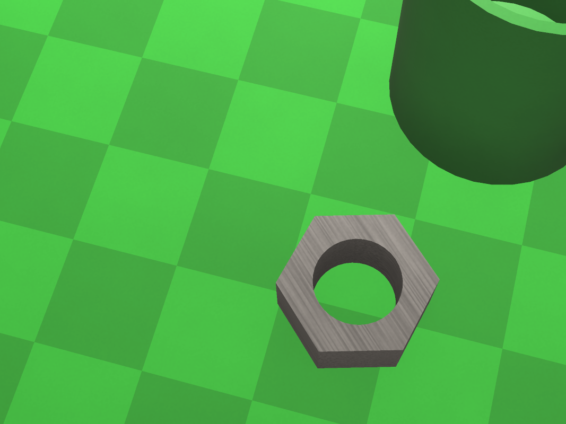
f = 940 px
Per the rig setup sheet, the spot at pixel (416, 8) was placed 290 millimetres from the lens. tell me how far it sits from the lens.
Depth: 290 millimetres.
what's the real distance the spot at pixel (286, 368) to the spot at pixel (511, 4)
I get 169 millimetres.
